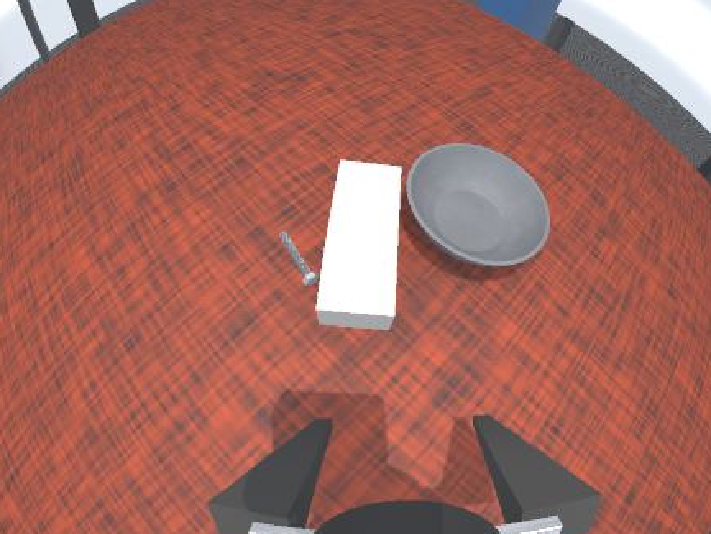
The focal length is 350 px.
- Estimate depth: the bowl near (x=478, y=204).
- The distance from the camera to the bowl near (x=478, y=204) is 10.4 inches.
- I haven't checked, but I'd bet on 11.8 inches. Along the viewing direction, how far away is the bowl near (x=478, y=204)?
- Measured from the camera, the bowl near (x=478, y=204) is 10.4 inches away.
